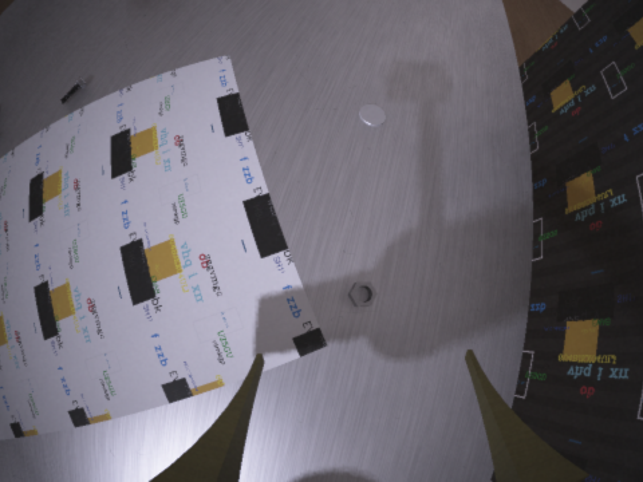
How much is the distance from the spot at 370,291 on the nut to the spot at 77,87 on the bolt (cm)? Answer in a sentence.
I'd say 26.6 centimetres.
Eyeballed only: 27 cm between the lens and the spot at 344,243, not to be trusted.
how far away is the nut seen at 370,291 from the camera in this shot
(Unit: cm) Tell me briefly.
Around 15.5 centimetres.
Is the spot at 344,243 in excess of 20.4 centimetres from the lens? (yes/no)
No.
